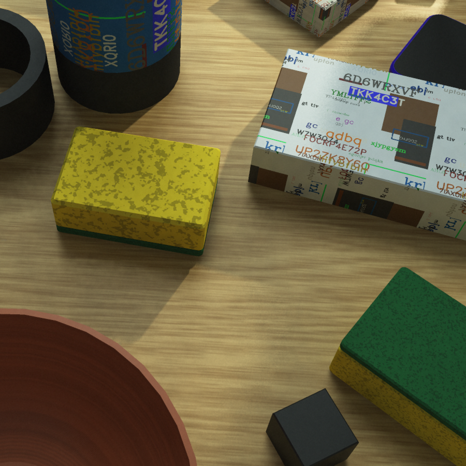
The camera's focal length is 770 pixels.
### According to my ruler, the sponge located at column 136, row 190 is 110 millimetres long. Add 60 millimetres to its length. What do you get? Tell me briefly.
That would be 170 millimetres.

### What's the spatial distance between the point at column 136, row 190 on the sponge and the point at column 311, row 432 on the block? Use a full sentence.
The Euclidean distance from the point at column 136, row 190 on the sponge to the point at column 311, row 432 on the block measures 199 millimetres.

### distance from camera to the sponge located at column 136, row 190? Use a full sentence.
The depth at the sponge located at column 136, row 190 is 534 millimetres.

